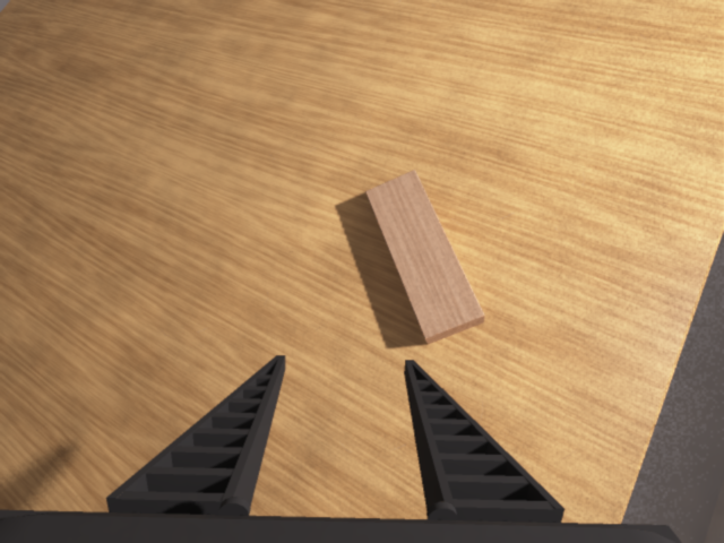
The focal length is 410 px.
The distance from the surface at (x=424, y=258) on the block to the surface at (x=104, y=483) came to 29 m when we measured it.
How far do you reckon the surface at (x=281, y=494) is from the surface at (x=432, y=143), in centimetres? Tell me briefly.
That's roughly 28.5 cm.
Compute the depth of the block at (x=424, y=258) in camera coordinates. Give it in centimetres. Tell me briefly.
Depth: 28.2 cm.
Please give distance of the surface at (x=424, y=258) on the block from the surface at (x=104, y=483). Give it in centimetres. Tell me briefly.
It looks closer to 29.2 cm, so I'd double-check that 29 m.
